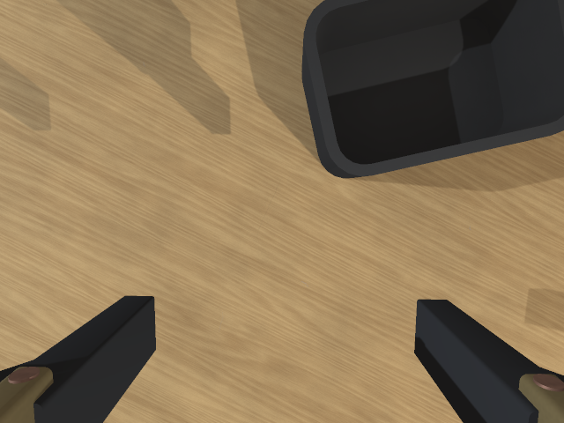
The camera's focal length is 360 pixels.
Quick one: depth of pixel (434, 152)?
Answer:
17.3cm
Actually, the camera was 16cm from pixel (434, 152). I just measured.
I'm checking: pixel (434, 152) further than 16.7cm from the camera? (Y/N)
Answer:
N
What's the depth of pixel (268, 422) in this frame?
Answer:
22.9cm
